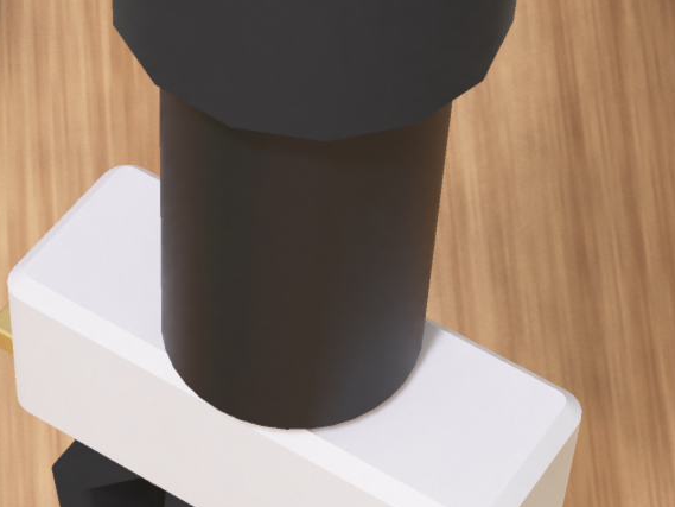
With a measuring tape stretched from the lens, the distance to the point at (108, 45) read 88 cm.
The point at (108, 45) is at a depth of 88 cm.
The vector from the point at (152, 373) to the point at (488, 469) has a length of 6 cm.
